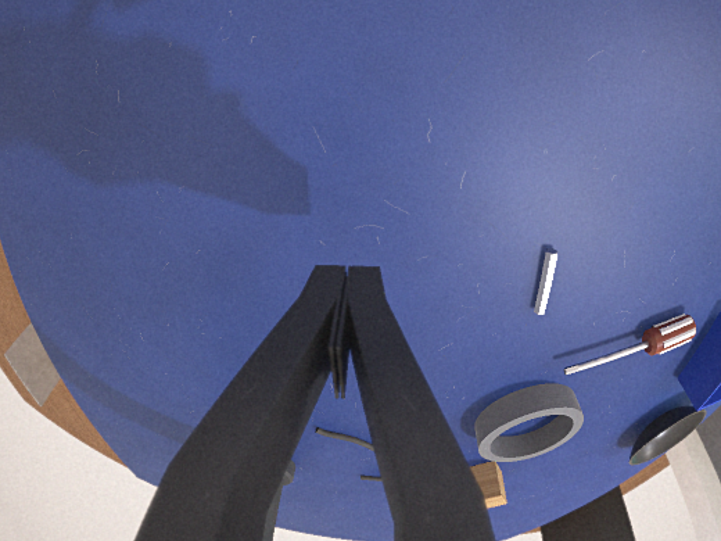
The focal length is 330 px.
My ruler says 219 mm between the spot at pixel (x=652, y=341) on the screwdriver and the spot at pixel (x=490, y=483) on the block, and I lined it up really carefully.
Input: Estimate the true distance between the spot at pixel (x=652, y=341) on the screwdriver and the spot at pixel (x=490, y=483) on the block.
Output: According to the information above, 219 mm.
